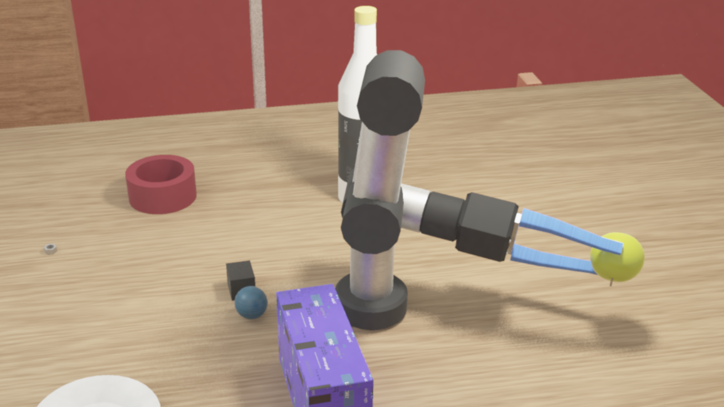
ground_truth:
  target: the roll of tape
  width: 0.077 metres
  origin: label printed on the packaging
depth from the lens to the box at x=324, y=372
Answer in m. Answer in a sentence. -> The depth is 0.691 metres.
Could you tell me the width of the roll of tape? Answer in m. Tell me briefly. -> 0.077 metres wide.
